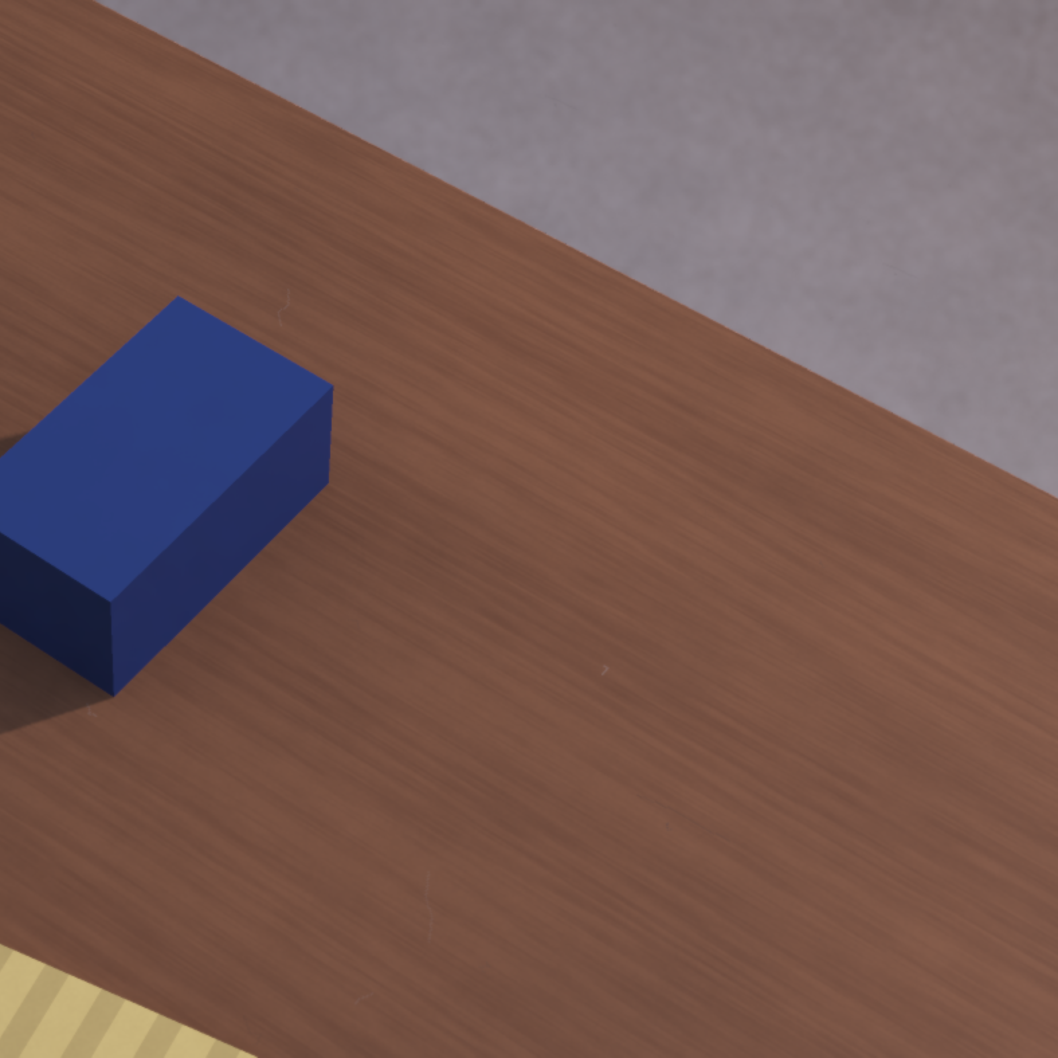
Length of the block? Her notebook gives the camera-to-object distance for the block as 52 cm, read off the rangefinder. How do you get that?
Distance ≈ 52.0 cm (given)
Edges: (6, 626), (278, 354)
Size in pixels = √((278 − 6)² + (626 − 354)²) = 385 px
Focal length ≈ 3150 px
Physical size = distance × size in pixels ÷ focal length = 52.0 × 385 ÷ 3150 = 6.4 cm
